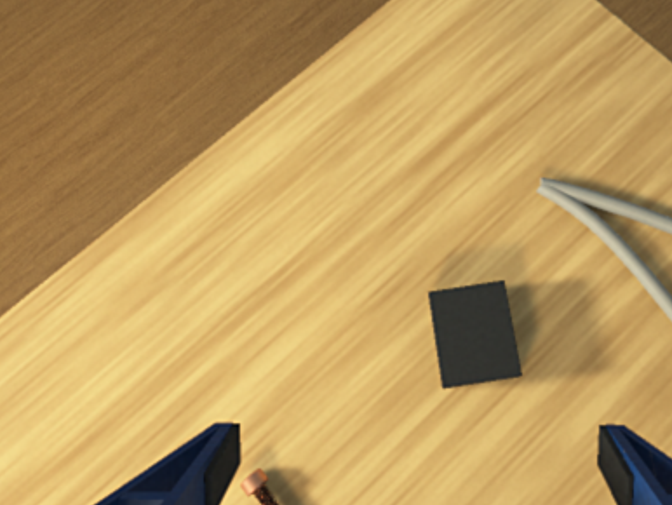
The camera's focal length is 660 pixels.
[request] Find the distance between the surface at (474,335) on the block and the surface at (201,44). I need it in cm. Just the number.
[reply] 108.9
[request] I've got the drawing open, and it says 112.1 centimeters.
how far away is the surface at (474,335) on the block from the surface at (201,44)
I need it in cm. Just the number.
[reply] 112.1
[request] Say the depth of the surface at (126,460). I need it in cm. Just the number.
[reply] 28.5
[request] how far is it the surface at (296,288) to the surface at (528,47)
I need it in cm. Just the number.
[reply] 15.2
